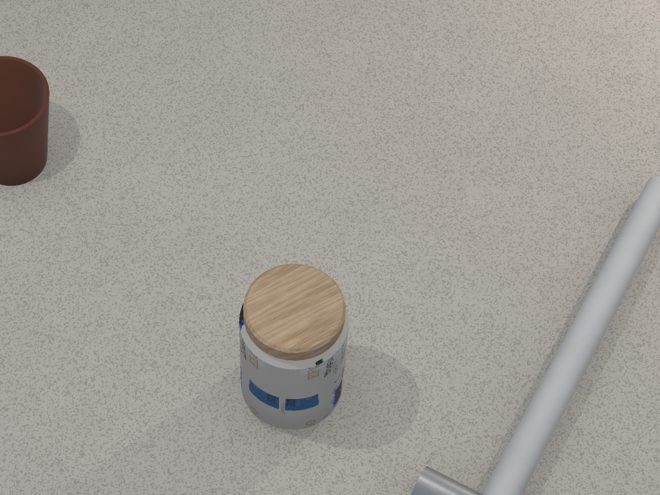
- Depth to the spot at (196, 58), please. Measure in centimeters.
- 126.9 cm.
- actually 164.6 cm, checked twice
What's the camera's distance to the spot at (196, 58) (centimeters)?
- 164.6 cm.
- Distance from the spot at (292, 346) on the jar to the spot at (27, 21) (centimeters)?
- 59 cm.
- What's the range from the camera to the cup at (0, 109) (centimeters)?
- 155.1 cm.
